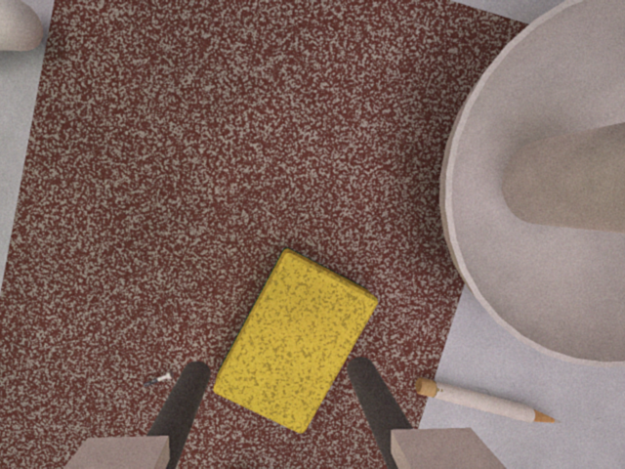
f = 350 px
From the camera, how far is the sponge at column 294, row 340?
20 centimetres

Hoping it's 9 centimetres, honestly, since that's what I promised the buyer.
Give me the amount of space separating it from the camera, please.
20 centimetres

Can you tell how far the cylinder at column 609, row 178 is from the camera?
16 centimetres

